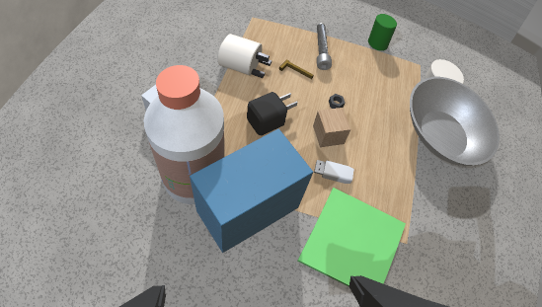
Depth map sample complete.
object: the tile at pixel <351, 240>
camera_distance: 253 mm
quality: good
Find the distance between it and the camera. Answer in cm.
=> 25.3
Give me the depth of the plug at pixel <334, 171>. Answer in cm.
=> 27.4
